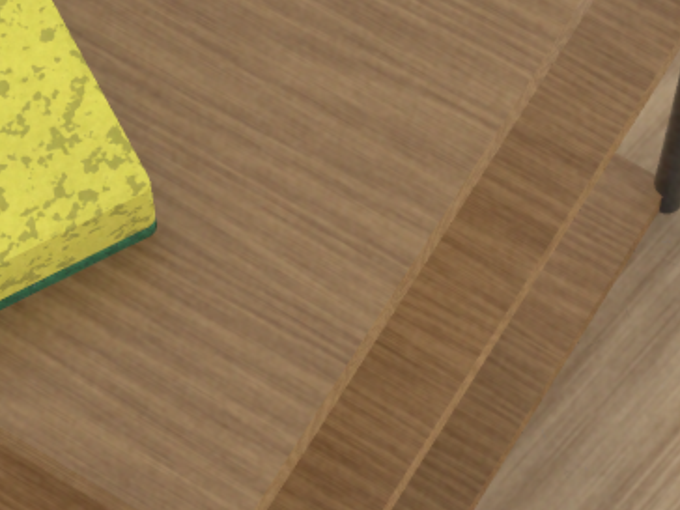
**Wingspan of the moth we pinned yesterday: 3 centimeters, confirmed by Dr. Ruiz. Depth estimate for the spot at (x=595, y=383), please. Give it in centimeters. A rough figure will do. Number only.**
126

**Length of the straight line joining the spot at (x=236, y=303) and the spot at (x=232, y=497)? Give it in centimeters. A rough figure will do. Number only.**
5

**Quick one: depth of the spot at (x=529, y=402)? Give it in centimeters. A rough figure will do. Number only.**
124

